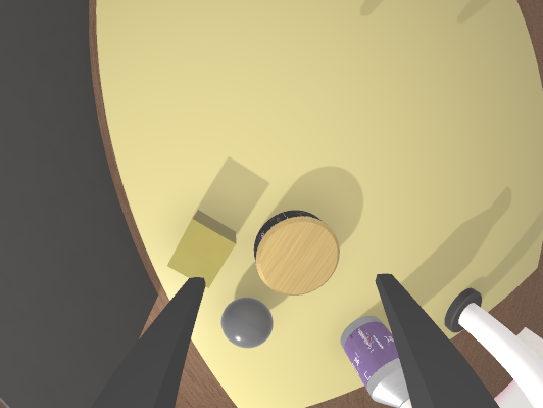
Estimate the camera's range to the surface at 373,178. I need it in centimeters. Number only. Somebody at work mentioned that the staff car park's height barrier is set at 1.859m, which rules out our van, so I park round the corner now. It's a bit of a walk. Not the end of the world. 26.6
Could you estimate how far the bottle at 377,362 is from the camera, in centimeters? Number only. 22.7
